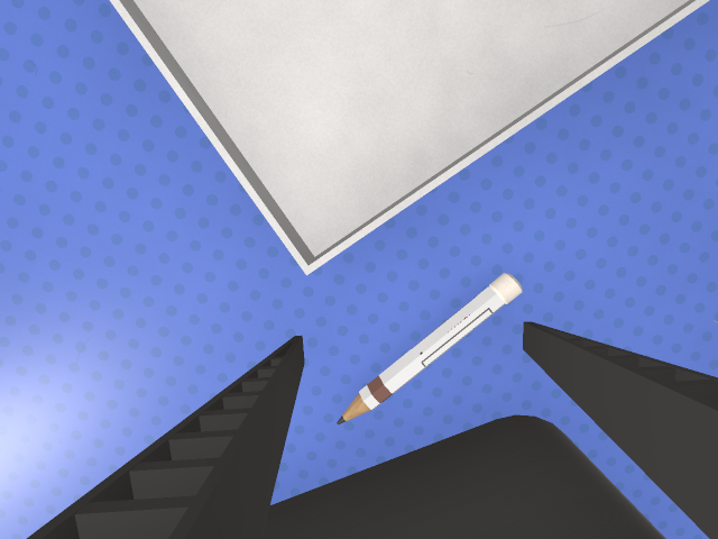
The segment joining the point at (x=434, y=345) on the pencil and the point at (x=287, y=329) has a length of 6 cm.
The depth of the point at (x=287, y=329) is 15 cm.
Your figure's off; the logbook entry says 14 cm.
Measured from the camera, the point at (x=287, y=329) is 14 cm away.
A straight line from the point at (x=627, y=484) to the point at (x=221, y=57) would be 22 cm long.
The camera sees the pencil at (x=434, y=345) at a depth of 13 cm.
